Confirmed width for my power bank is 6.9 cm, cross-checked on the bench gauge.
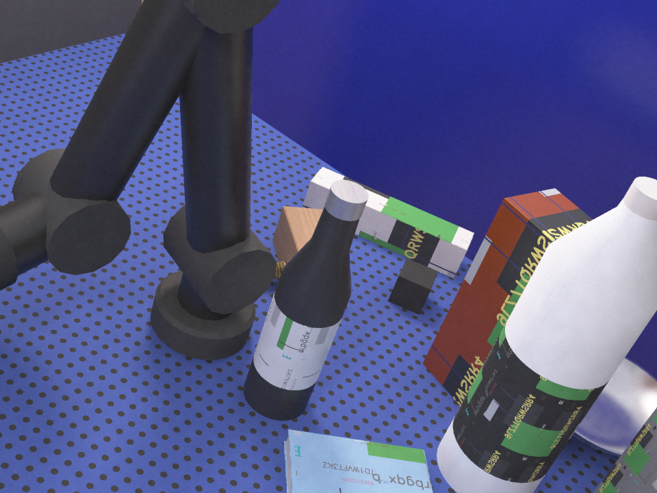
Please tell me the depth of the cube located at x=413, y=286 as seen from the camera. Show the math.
Actual size ≈ 3.6 cm
Endpoints: (397, 279), (429, 293)
Apparent size = √((429 − 397)² + (293 − 279)²) = 35 px
Focal length ≈ 930 px
Depth = focal length × actual size / apparent size = 930 × 3.6 / 35 = 95.7 cm
